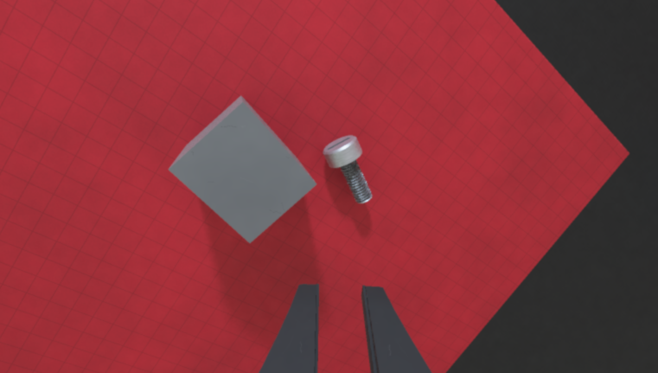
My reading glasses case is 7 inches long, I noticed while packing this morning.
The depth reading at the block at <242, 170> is 6 inches.
